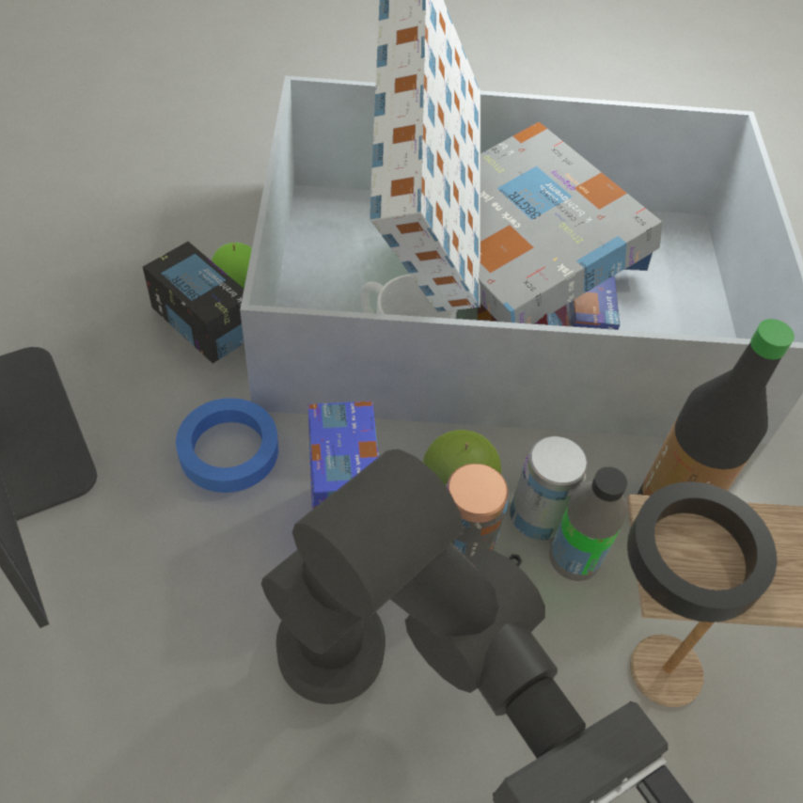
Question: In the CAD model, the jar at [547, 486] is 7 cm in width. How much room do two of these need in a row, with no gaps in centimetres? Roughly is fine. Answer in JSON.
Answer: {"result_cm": 14}

